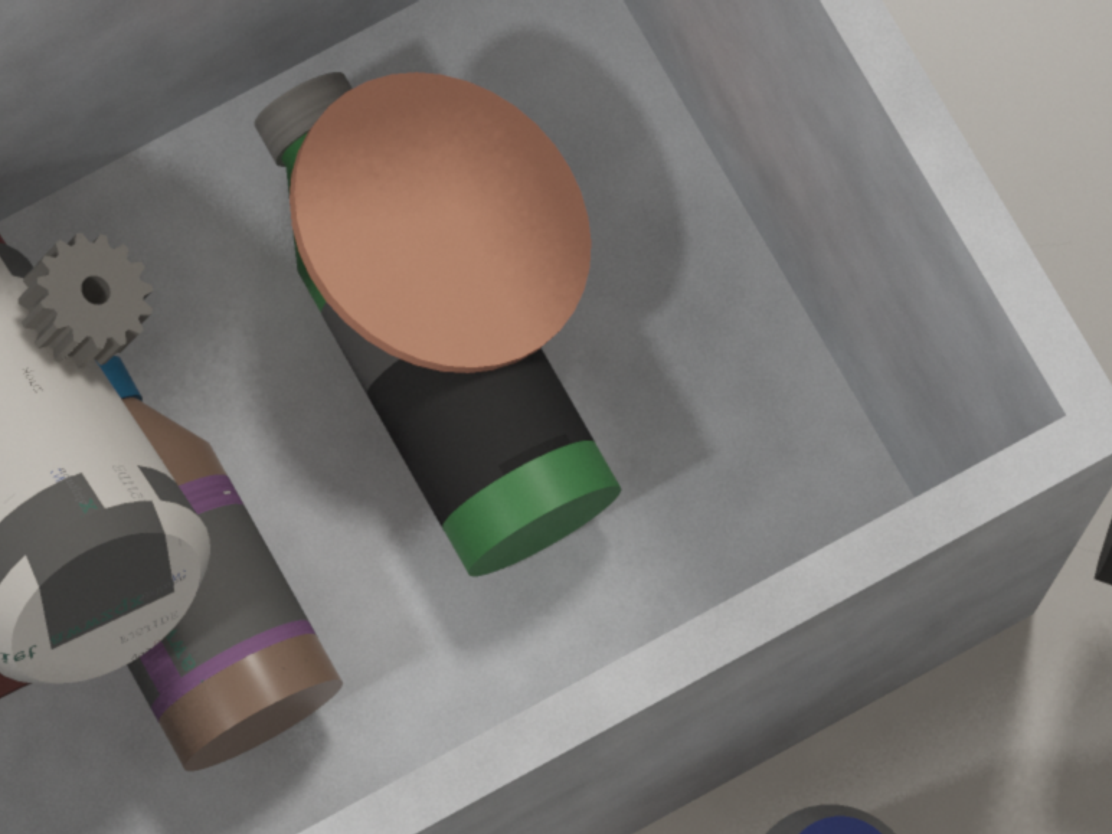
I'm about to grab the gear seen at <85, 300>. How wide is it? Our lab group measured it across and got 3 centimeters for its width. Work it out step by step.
Physical size = 3.0 cm, as given
There's nothing to calculate: the width is 3.0 cm.
